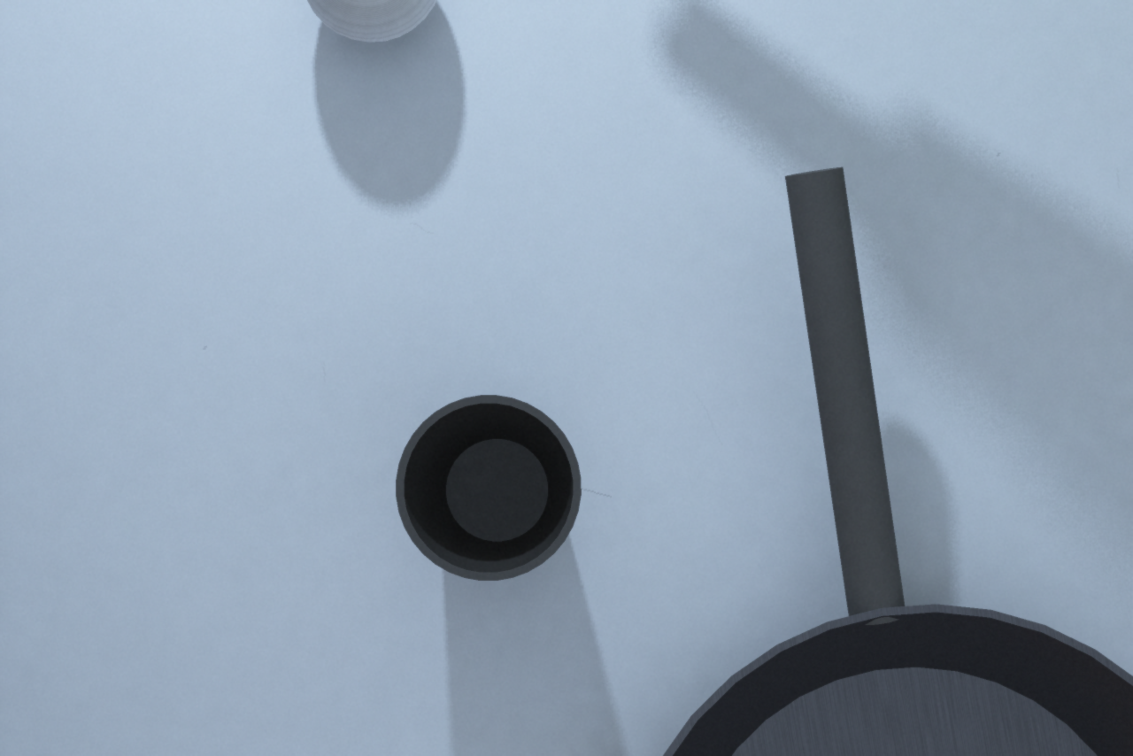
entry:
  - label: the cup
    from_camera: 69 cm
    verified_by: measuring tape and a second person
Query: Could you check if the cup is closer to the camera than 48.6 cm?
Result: no
